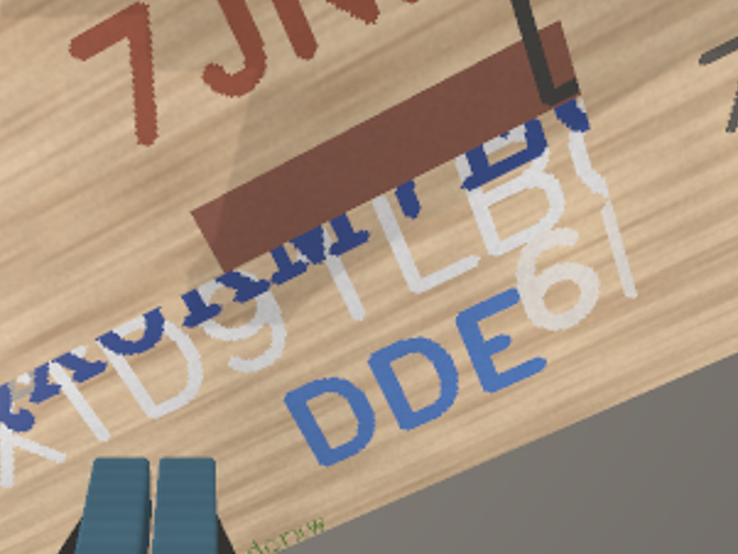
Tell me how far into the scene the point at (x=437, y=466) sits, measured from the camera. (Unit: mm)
About 120 mm.
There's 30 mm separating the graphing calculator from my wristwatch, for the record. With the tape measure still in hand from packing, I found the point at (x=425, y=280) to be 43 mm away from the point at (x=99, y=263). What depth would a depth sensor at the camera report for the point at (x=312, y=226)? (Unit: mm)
About 99 mm.
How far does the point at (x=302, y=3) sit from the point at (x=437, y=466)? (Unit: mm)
About 70 mm.
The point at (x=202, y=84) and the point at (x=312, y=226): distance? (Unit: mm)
About 23 mm.
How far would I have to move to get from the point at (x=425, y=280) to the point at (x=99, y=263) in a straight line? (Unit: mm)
43 mm.
